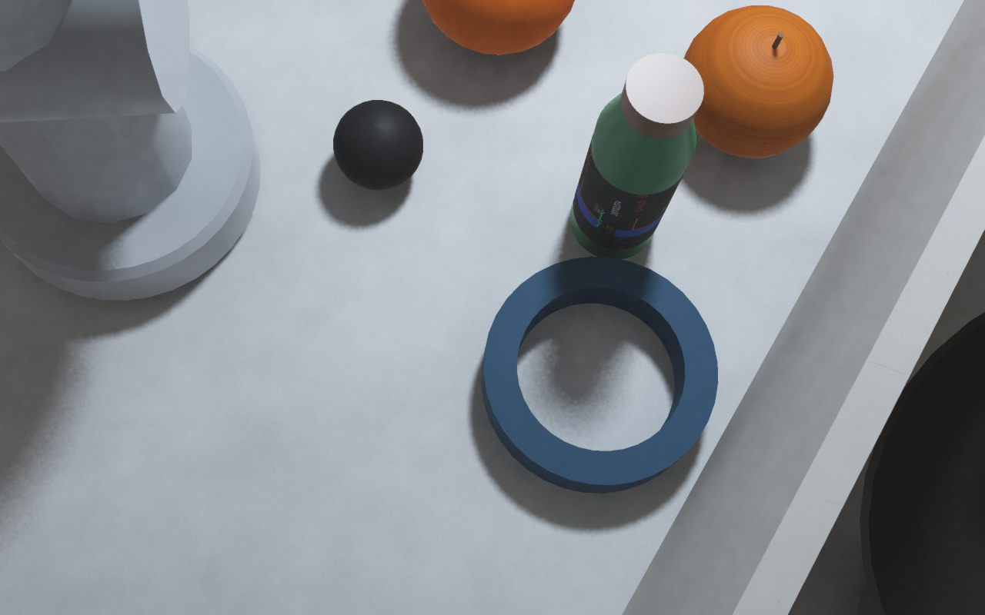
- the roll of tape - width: 105 millimeters
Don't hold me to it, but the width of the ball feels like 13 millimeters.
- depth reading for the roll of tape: 536 millimeters
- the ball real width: 41 millimeters
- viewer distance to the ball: 529 millimeters
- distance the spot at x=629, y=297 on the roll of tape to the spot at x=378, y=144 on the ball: 135 millimeters
